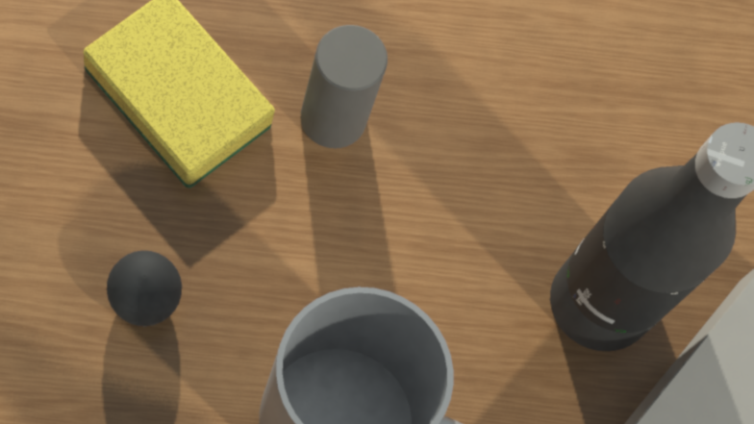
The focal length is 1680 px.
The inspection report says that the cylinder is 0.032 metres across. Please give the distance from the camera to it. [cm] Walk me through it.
Actual size ≈ 3.2 cm, as given
Opposite edges: (309, 78), (376, 95)
Size in pixels = √((376 - 309)² + (95 - 78)²) = 69 px
Depth = focal length · actual size / size in pixels = 1680 · 3.2 / 69 = 77.9 cm
